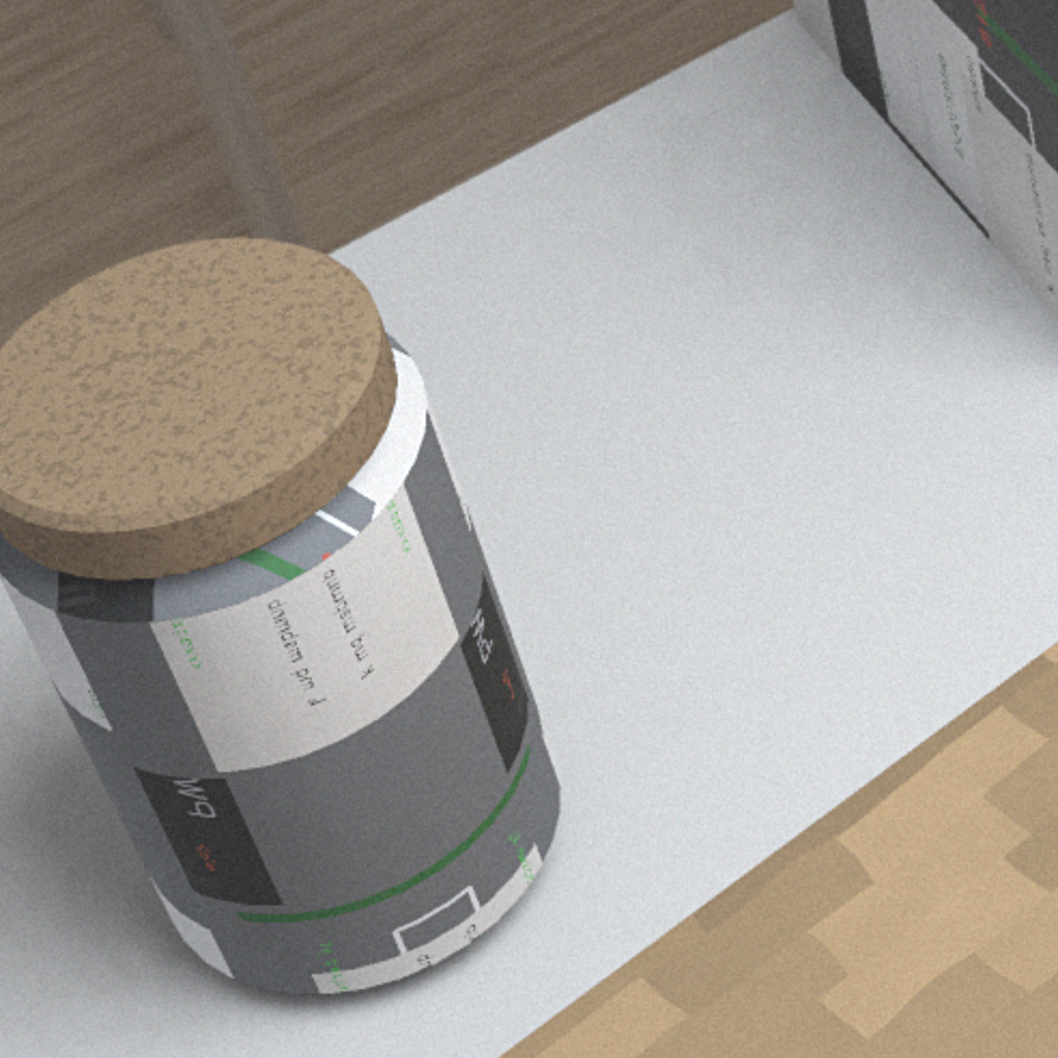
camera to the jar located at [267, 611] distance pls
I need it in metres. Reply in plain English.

Roughly 0.504 m.

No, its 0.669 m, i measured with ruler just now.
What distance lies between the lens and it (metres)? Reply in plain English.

The stated value is 0.669 m.

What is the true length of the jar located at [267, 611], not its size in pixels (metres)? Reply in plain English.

0.189 m.

